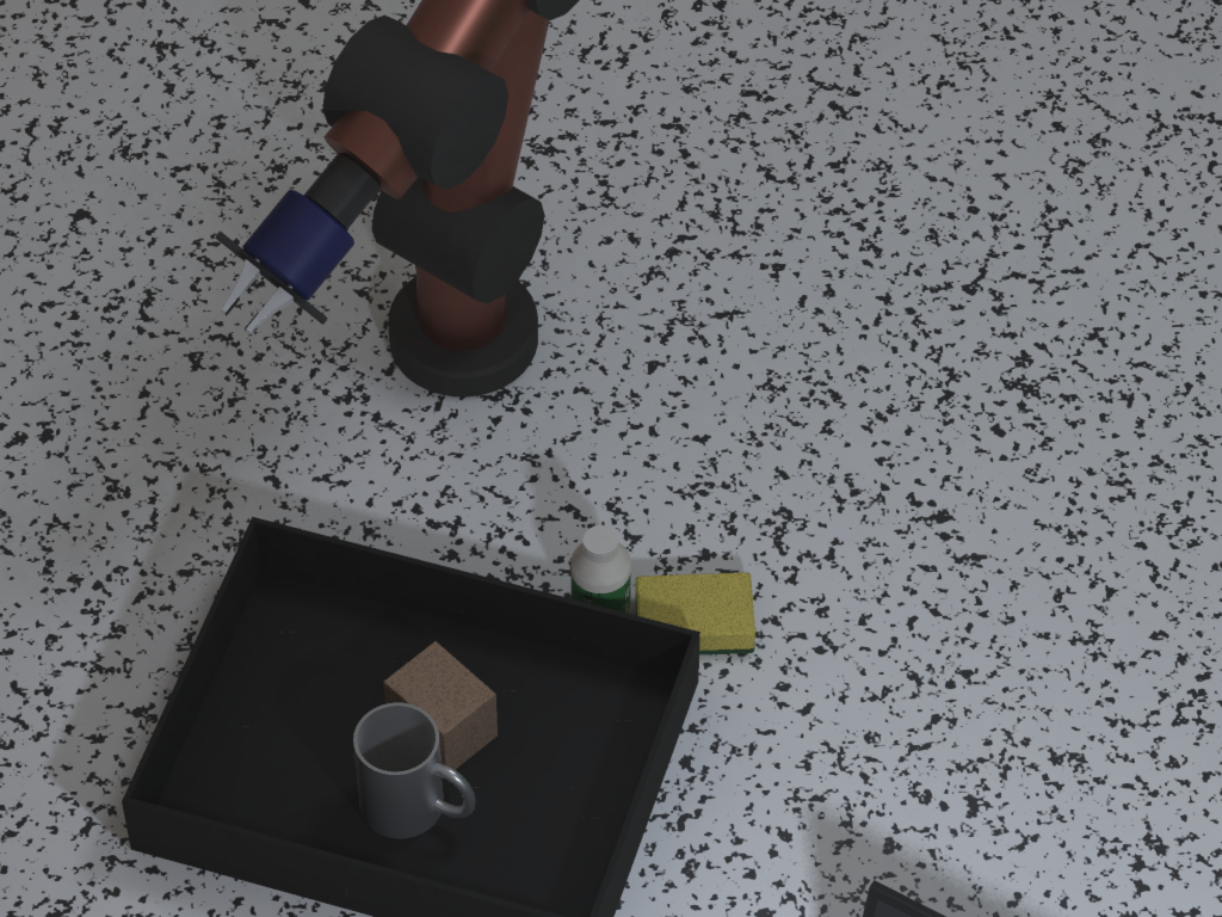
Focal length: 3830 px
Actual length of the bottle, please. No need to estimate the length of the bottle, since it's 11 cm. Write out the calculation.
Physical size ~ 11.0 cm (your figure)
No estimate is needed, so the answer is 11.0 cm.
